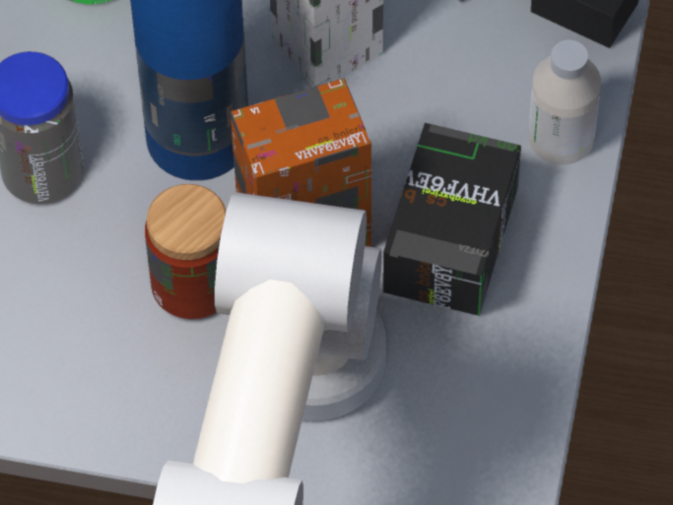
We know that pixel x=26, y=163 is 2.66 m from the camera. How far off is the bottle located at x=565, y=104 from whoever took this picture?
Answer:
2.66 m.
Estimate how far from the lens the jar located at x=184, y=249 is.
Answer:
2.57 m.
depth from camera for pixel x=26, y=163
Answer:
2.66 m.
